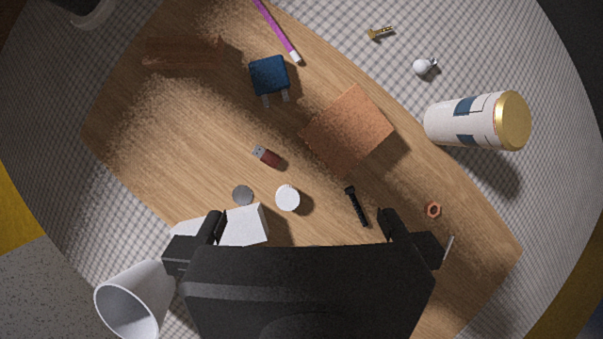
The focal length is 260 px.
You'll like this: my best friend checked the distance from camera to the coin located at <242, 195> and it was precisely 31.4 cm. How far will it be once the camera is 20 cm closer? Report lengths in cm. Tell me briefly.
That would be 11.4 cm.
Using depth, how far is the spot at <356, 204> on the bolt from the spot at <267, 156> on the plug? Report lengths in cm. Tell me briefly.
I get 12.5 cm.
